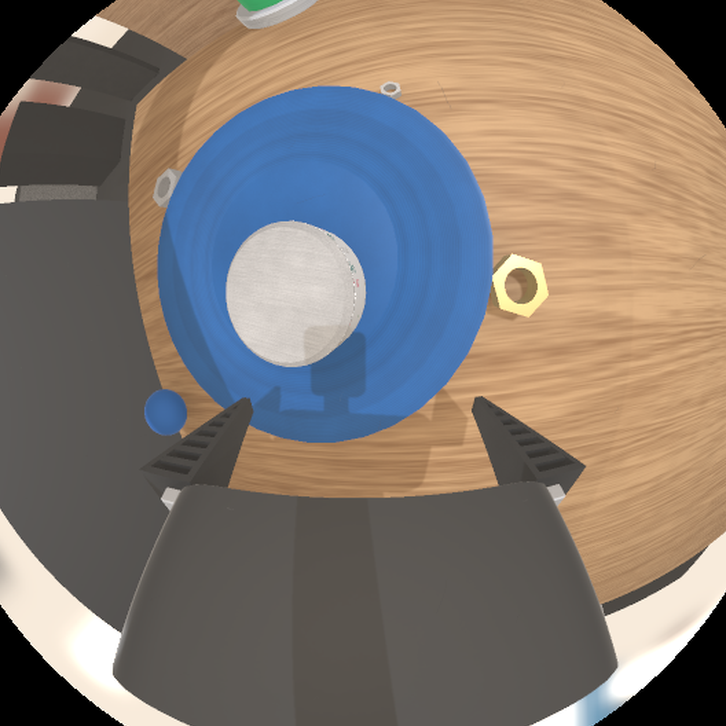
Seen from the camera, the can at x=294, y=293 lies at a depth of 13.8 cm.
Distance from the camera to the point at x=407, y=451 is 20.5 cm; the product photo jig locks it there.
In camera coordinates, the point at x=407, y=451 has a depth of 20.5 cm.
